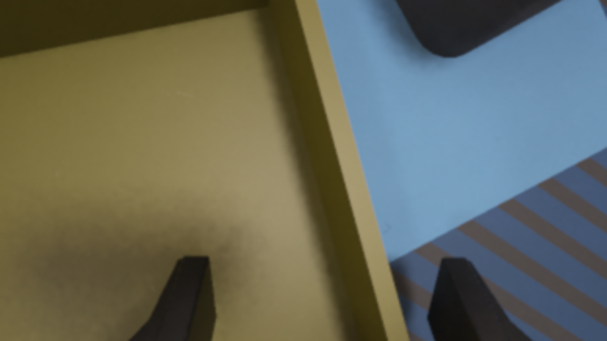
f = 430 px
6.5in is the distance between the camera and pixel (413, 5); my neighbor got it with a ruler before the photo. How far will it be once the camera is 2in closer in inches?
4.5
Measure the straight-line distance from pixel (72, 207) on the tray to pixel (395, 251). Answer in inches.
4.5
